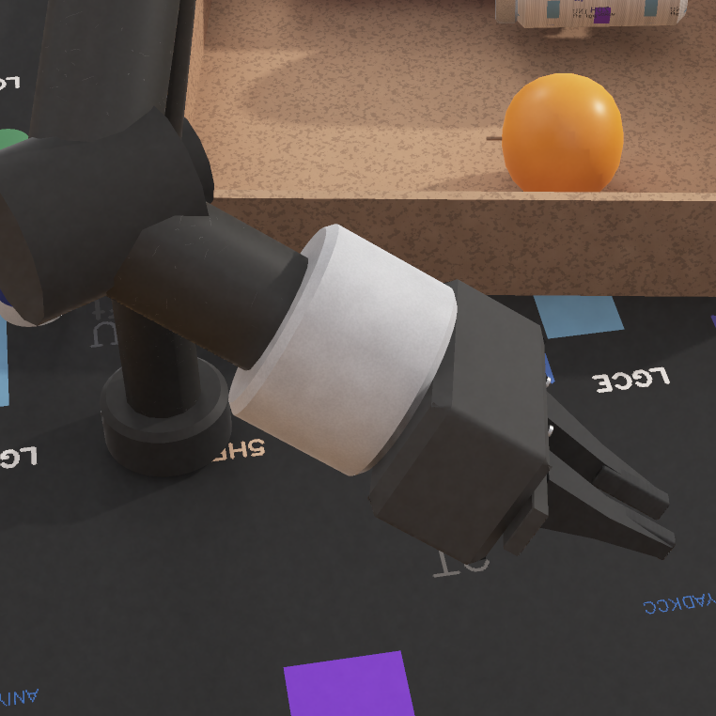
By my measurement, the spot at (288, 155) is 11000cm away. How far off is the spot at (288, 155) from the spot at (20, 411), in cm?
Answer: Approximately 27.9cm.
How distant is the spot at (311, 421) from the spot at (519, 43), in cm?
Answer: Approximately 80cm.
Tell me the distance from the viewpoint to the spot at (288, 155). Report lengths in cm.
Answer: I think there's been a mix-up: it looks like 124.9cm, not 11000cm.
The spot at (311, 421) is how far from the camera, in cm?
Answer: Approximately 58.9cm.
